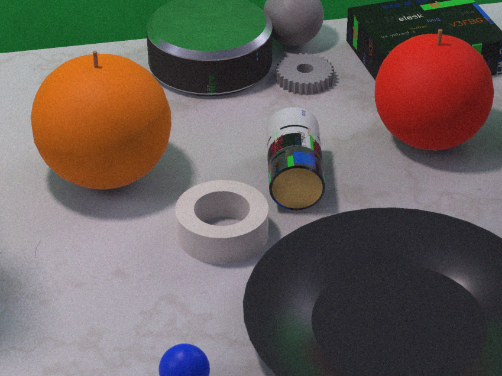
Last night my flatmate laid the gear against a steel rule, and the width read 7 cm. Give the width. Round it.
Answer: 7 cm.
